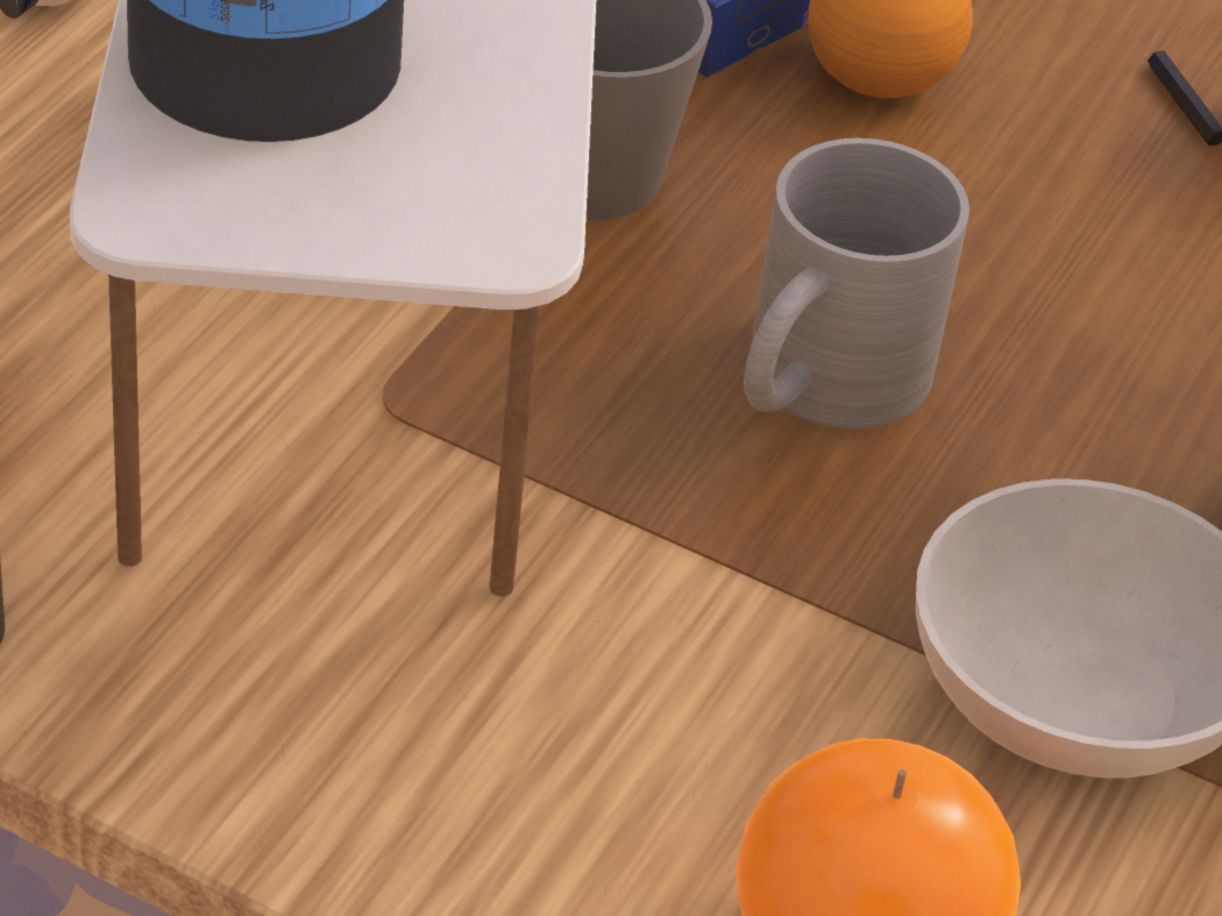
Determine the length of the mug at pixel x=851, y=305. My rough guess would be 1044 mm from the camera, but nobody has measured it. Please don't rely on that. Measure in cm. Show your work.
Depth ≈ 110.6 cm
Edge pixels: (833, 426), (882, 140)
Size in the image = √((882 - 833)² + (426 - 140)²) = 290 px
Focal length ≈ 3120 px
Actual size = depth × size in the image / focal length = 110.6 × 290 / 3120 = 10.3 cm
